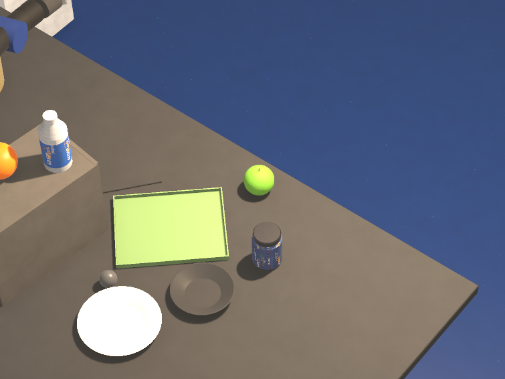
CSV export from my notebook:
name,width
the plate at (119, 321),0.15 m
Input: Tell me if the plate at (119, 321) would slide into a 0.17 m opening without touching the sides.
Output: yes
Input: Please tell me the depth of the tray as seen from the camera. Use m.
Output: 2.67 m
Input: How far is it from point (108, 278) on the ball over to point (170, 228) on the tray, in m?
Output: 0.18 m
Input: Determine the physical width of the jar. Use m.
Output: 0.05 m
